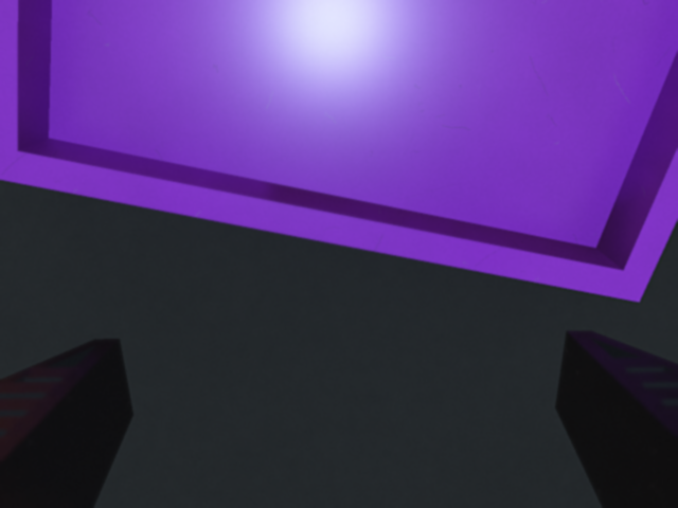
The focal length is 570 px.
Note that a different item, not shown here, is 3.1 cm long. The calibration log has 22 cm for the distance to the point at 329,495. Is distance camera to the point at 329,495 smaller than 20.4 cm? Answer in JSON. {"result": false}
